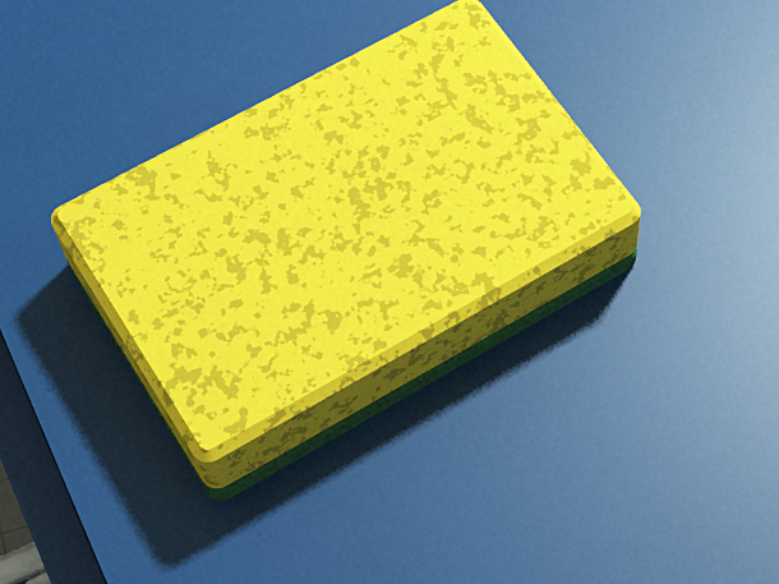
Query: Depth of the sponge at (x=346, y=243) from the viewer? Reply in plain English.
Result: Around 44.5 cm.
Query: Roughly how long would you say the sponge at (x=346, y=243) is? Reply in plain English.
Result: It measures roughly 11.4 cm.
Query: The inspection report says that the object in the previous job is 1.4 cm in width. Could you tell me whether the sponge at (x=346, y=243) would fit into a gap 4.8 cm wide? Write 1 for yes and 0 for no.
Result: 0
